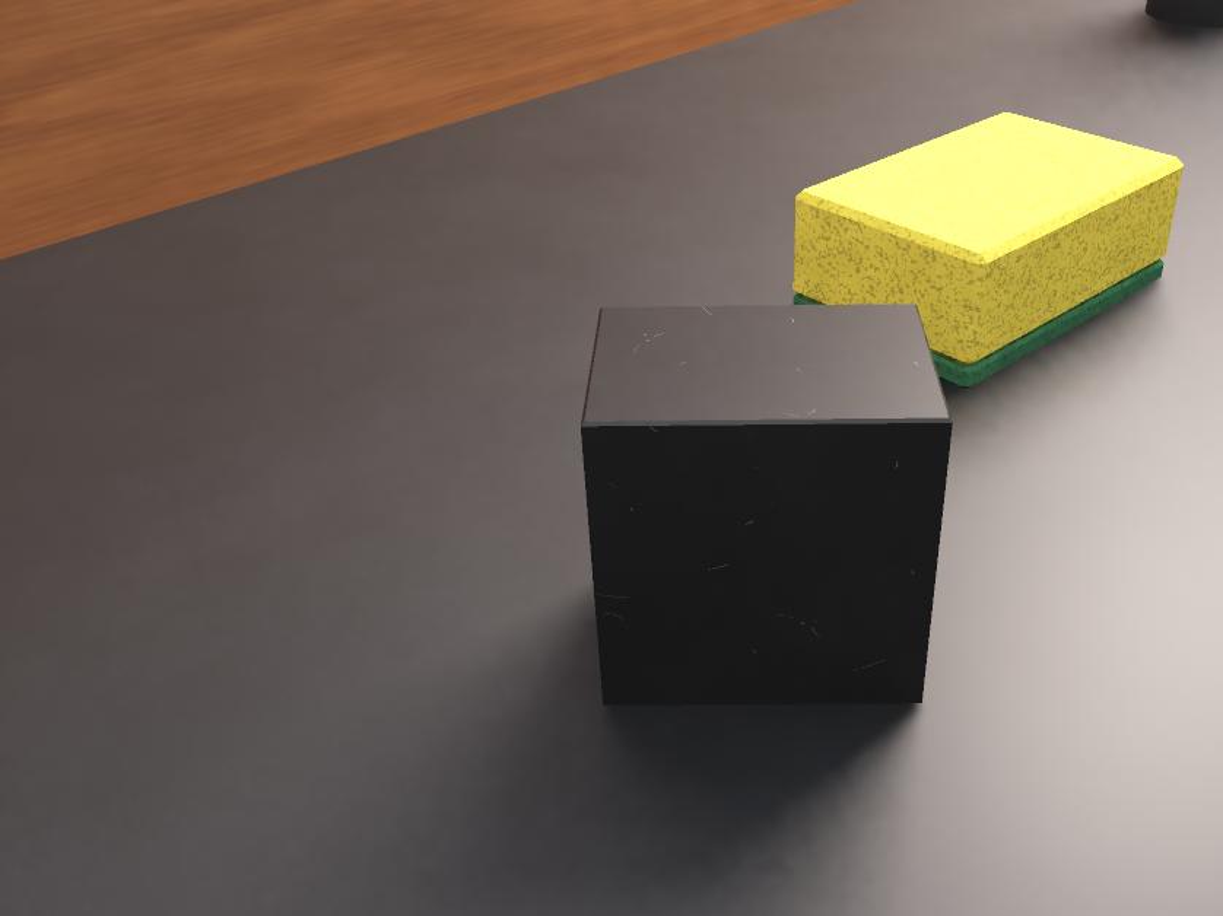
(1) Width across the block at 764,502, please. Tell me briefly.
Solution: Something like 0.058m.
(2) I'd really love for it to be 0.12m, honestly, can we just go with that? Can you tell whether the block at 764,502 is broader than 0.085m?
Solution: No.
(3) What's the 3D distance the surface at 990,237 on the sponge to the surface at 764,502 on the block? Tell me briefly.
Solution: Somewhere around 0.14m.
